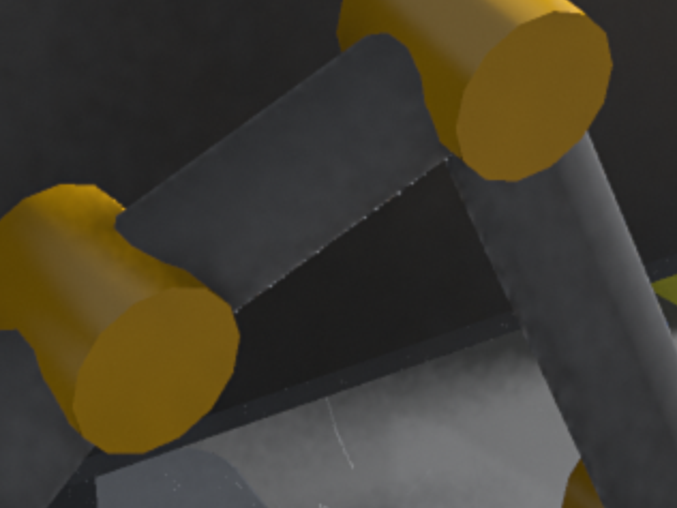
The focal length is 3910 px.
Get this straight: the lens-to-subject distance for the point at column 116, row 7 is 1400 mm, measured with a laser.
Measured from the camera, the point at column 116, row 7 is 1400 mm away.
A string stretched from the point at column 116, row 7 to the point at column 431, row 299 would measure 221 mm.
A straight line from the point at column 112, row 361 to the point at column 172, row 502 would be 411 mm long.
